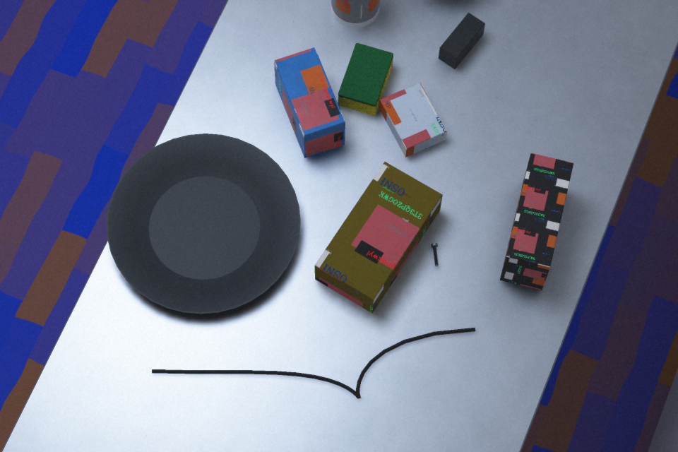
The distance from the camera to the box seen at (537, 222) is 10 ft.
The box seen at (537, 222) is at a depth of 10 ft.
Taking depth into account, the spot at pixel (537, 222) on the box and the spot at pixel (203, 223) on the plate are 2 ft apart.
